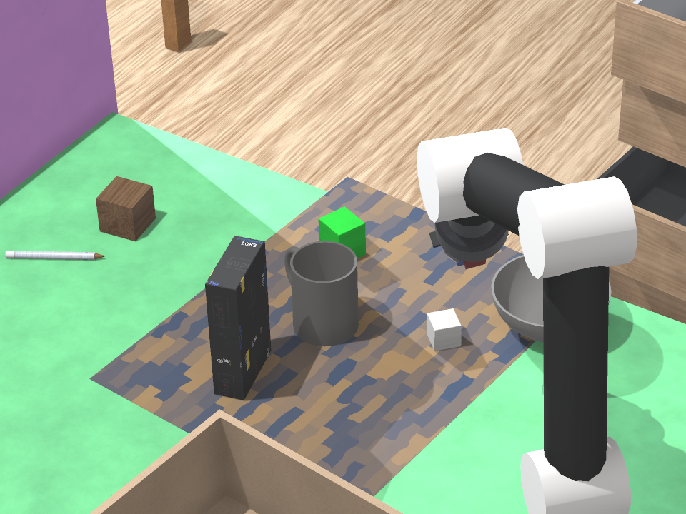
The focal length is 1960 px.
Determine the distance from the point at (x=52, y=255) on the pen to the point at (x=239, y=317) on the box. Roughly 0.39 m
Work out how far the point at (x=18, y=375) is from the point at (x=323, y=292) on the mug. Roughly 0.38 m
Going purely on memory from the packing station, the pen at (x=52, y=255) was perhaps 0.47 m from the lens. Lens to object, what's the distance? Roughly 2.49 m
